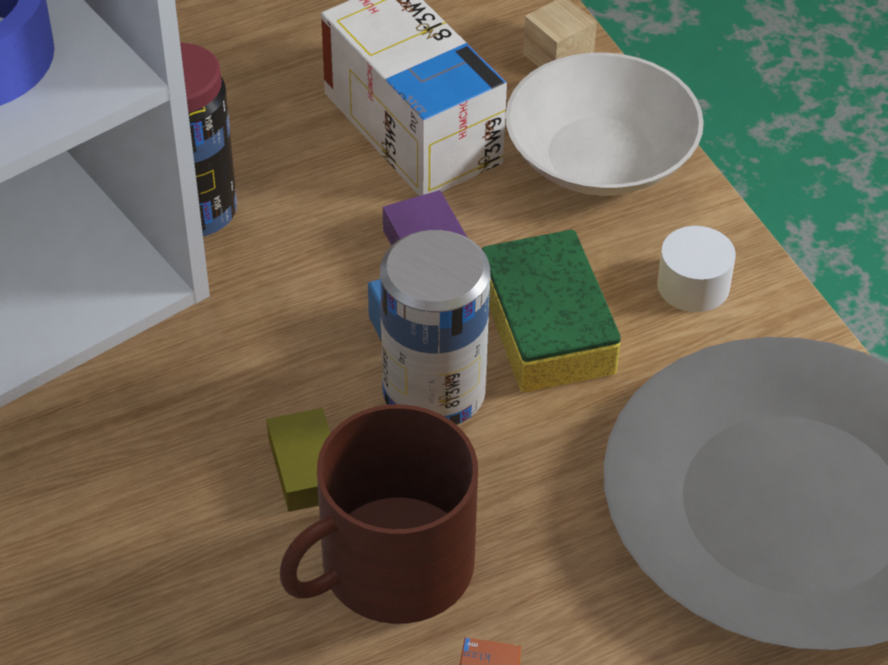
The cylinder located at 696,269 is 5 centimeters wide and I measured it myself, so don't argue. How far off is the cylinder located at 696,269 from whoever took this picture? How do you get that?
True size = 5.0 cm (as stated)
Edge pixels: (659, 264), (731, 273)
Size in pixels = √((731 - 659)² + (273 - 264)²) = 73 px
Focal length ≈ 2010 px
Depth = focal length × true size / size in pixels = 2010 × 5.0 / 73 = 137.7 cm
